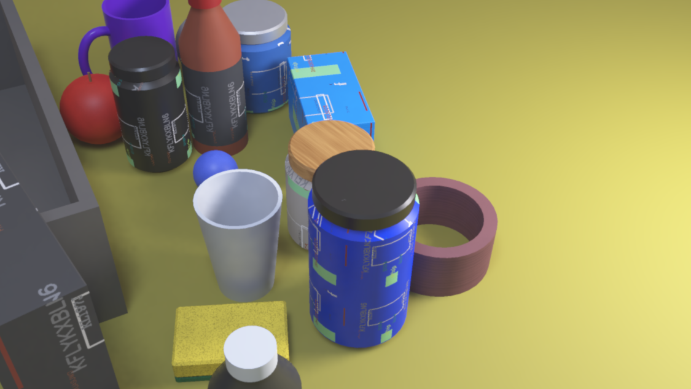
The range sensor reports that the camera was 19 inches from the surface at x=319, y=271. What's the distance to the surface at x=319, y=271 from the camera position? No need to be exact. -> 19 inches.
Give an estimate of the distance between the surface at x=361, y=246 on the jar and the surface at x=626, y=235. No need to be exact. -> 10 inches
